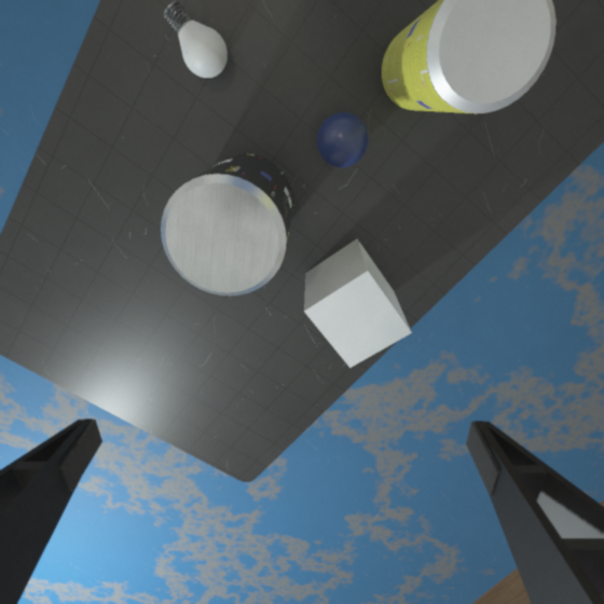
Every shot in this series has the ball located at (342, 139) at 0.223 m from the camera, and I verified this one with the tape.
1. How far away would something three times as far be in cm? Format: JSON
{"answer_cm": 66.9}
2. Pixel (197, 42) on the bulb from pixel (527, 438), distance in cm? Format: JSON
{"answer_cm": 39.6}
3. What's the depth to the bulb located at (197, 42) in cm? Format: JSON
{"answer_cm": 21}
